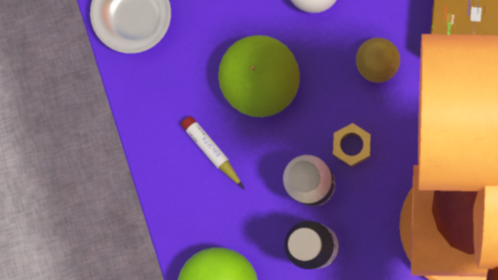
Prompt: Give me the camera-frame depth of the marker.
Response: around 106.7 cm

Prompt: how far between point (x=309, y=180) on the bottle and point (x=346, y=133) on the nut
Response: around 10.8 cm

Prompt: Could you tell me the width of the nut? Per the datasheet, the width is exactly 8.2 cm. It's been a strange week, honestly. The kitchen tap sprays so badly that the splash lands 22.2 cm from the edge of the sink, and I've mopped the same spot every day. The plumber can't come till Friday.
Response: 8.2 cm

